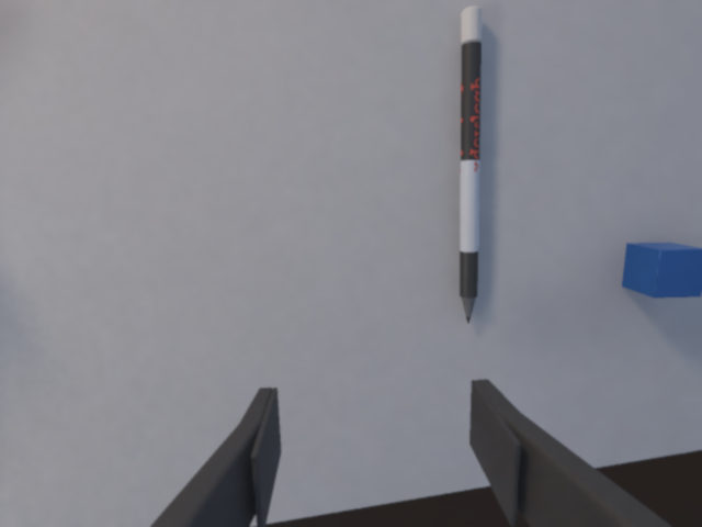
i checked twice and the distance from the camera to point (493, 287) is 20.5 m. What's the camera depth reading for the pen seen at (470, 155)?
About 18.5cm.
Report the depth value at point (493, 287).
That 20.5 m doesn't fit this picture. I'd estimate 20.5cm.
